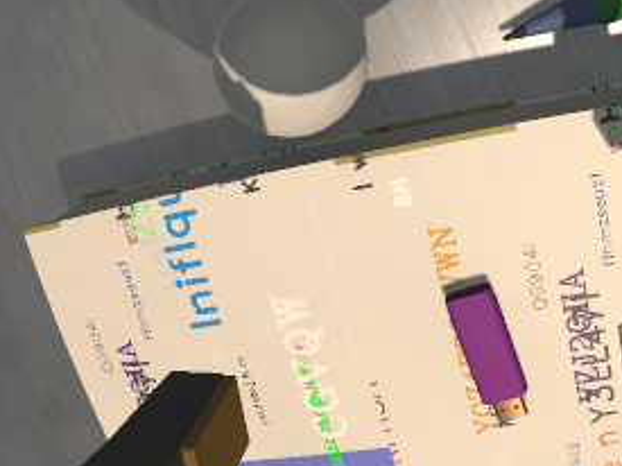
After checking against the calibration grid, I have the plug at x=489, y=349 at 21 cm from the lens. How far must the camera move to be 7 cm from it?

That comes to 14 cm.

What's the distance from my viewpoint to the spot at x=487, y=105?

Depth: 23.6 cm.

